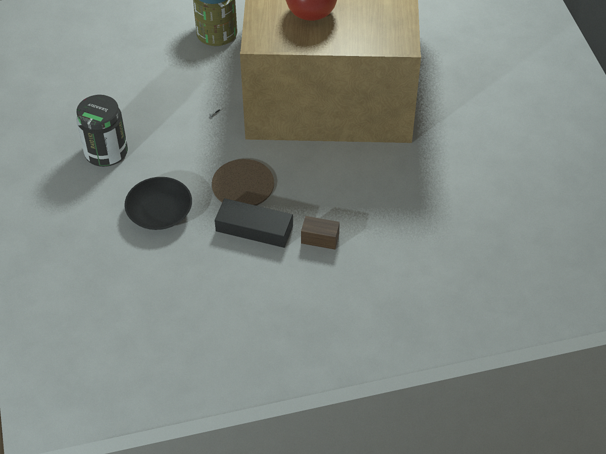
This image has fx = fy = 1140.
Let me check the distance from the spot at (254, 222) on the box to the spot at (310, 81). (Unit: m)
Approximately 0.25 meters

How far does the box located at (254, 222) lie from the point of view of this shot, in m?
Approximately 1.8 meters

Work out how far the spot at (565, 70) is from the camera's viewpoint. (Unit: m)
Approximately 2.05 meters

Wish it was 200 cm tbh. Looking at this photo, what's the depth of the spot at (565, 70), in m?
Approximately 2.05 meters

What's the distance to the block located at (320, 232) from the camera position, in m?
Approximately 1.78 meters

